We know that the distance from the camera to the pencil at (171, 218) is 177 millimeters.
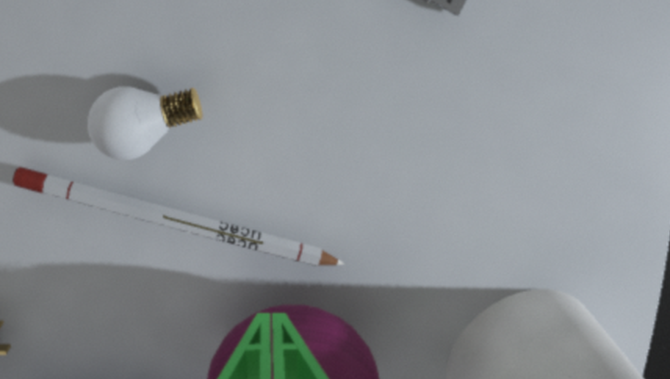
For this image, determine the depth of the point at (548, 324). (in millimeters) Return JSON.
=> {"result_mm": 187}
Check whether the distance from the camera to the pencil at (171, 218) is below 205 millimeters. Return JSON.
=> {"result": true}
